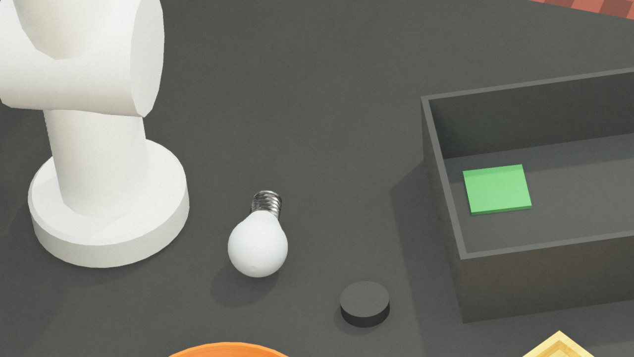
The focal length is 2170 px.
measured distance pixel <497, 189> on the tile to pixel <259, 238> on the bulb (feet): 0.7
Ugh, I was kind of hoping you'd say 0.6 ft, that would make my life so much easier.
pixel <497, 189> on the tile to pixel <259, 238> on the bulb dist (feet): 0.7
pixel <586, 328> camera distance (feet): 5.8
